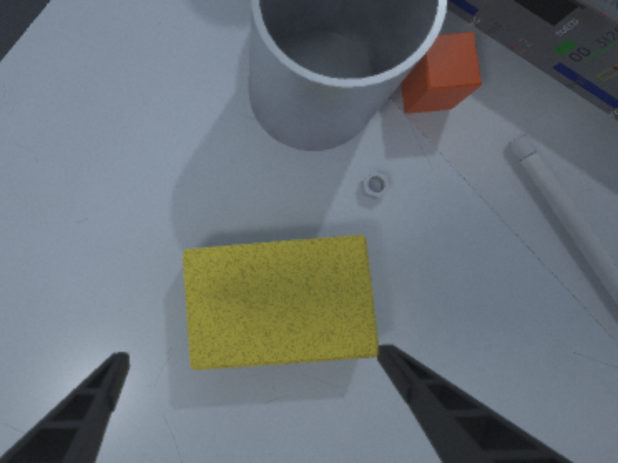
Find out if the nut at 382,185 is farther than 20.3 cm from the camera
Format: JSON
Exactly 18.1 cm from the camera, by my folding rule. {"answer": false}
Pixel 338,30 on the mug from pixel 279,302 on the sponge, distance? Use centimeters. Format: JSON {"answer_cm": 11.5}
